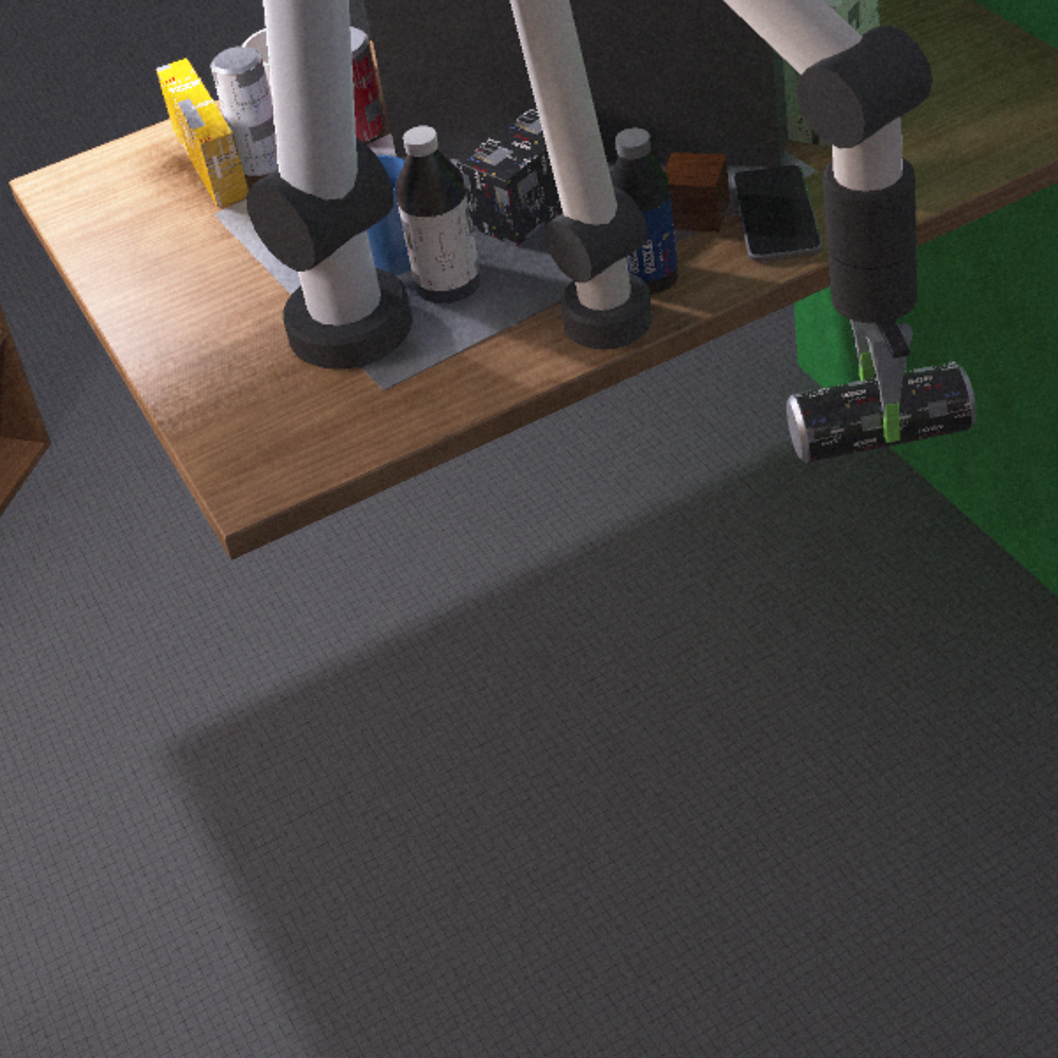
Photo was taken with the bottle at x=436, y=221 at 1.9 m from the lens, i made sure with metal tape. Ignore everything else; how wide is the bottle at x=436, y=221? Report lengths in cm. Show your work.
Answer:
Depth ≈ 190.0 cm, as given
Edges: (402, 220), (468, 208)
Apparent size = √((468 − 402)² + (220 − 208)²) = 67 px
Focal length ≈ 1950 px
Physical size = depth × apparent size / focal length = 190.0 × 67 / 1950 = 6.5 cm
